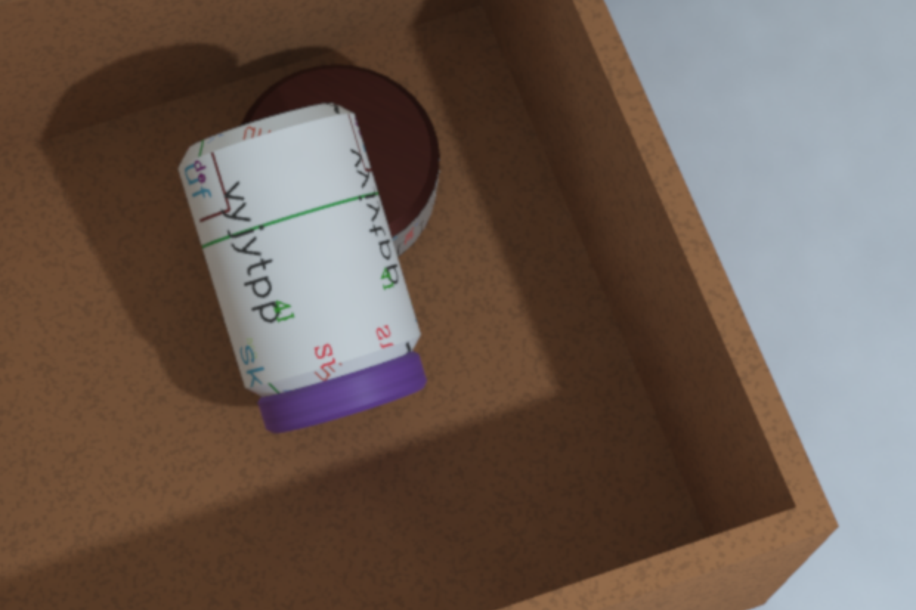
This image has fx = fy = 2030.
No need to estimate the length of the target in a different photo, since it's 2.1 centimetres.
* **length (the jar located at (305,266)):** 11 centimetres
